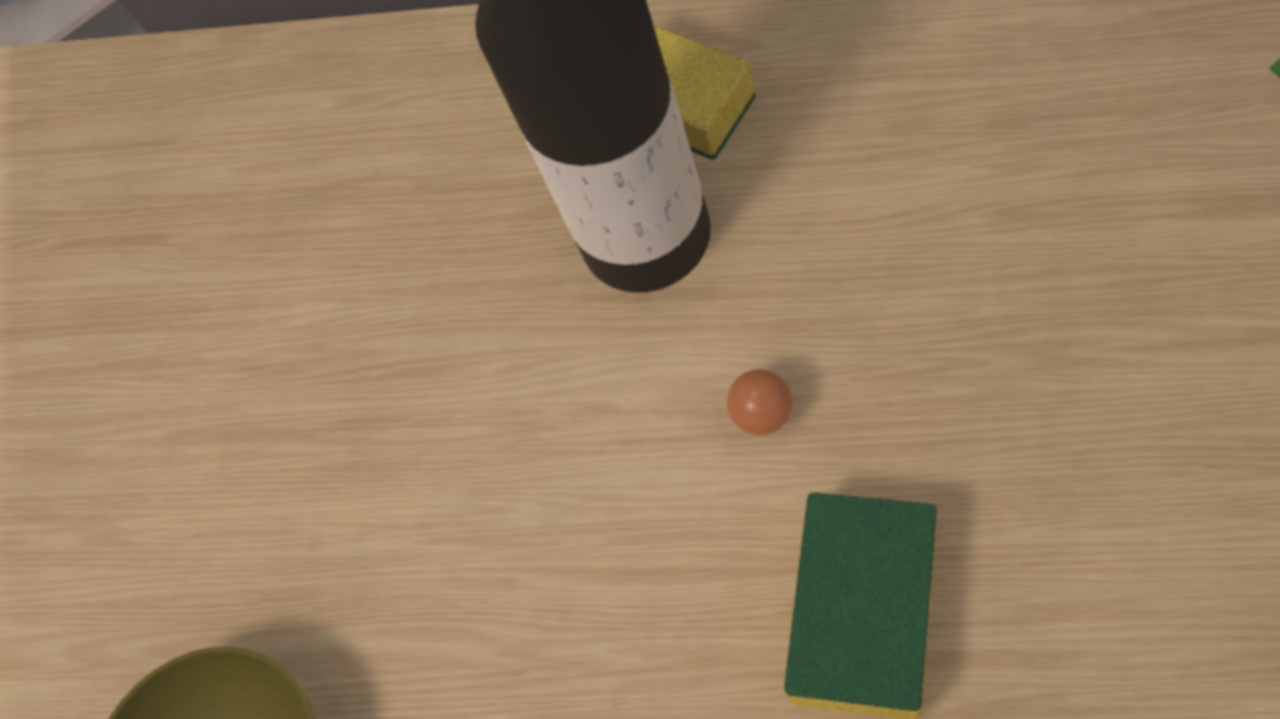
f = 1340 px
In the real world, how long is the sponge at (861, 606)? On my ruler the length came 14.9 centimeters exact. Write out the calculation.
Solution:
Real size = 14.9 cm (your figure)
No estimate is needed, so the answer is 14.9 cm.
